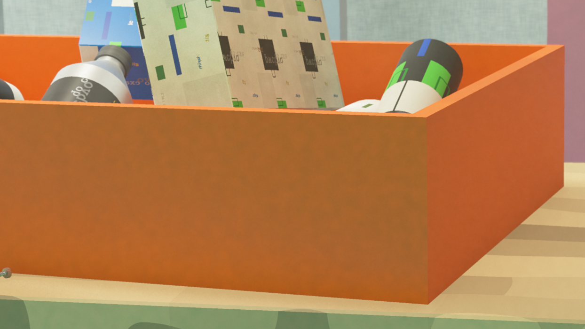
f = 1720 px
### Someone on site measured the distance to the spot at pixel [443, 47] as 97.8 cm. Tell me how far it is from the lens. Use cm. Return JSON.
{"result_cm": 97.8}

